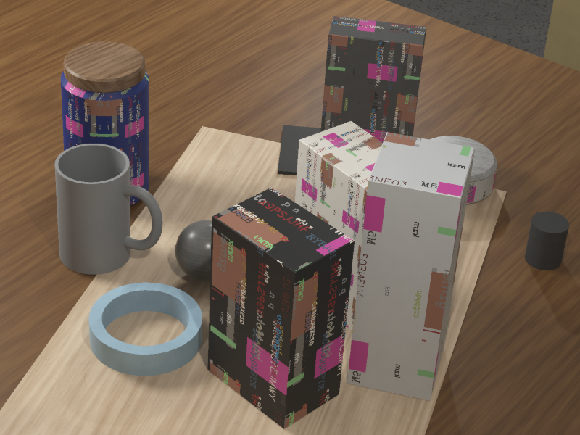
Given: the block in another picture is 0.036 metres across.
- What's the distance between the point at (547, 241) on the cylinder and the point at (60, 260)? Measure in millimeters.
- 460 millimetres
